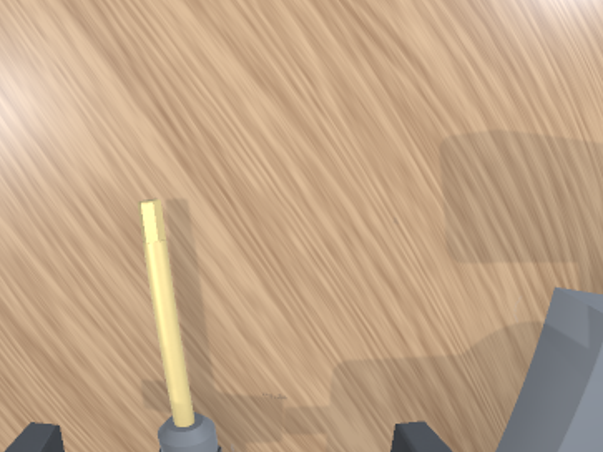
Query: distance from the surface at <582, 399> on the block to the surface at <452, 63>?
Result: ~10 cm
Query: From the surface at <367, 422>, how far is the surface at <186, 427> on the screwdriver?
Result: ~6 cm
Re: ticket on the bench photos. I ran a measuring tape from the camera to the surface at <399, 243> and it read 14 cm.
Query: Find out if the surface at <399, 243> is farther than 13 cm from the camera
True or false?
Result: true
